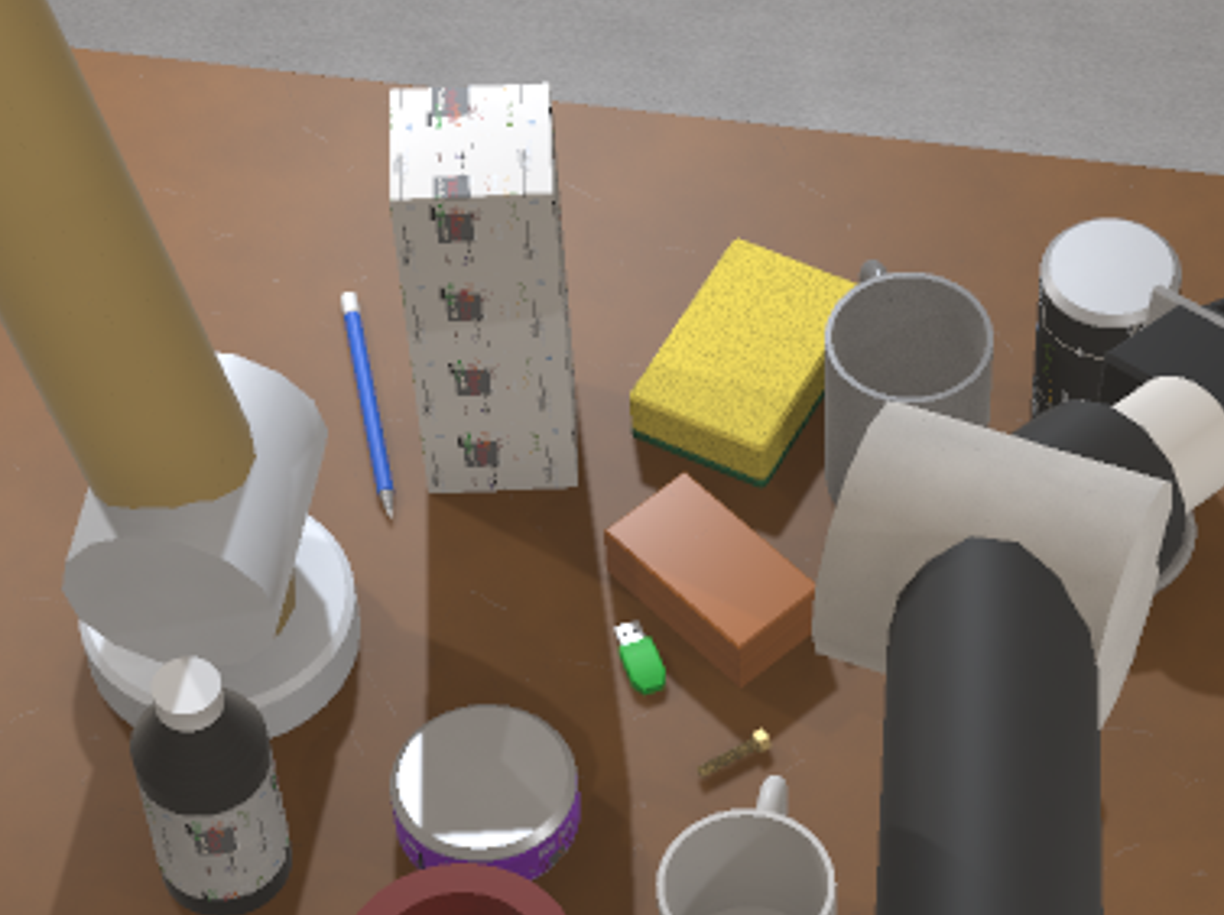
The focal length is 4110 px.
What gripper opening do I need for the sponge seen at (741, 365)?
That'd be about 0.08 m.
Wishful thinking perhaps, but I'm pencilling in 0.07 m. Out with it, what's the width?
That'd be about 0.08 m.
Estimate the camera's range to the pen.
Somewhere near 2.02 m.
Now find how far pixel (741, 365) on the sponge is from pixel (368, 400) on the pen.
0.19 m
